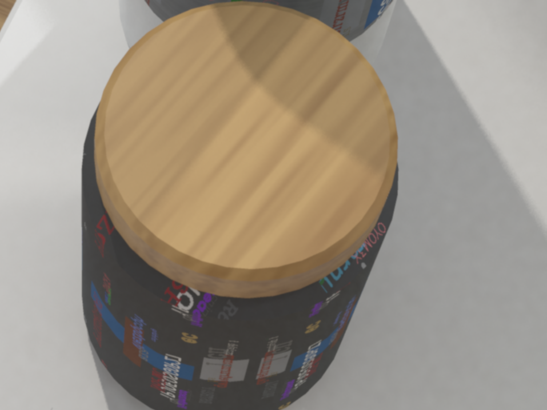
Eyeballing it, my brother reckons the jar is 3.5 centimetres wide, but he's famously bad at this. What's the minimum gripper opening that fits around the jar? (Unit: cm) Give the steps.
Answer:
Depth: about 43.7 cm
Endpoints: (83, 151), (370, 270)
Size in pixels = sqrt((370 - 83)^2 + (270 - 151)^2) = 311 px
Focal length: about 1990 px
True size = depth * size in pixels / focal length = 43.7 * 311 / 1990 = 6.8 cm
